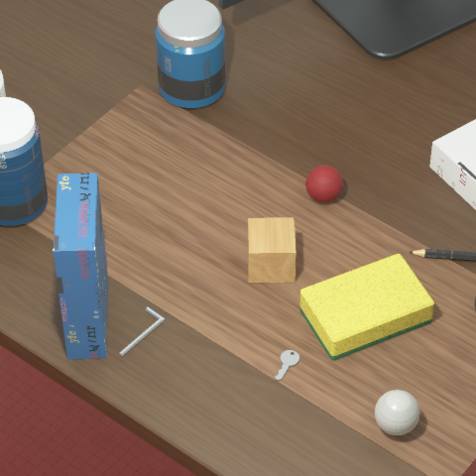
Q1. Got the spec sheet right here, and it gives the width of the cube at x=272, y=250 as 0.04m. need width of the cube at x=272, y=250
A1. Using the given value, 0.04m.

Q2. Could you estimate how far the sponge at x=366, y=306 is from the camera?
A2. 1.45m.

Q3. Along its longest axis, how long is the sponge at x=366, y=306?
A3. 0.1m end to end.

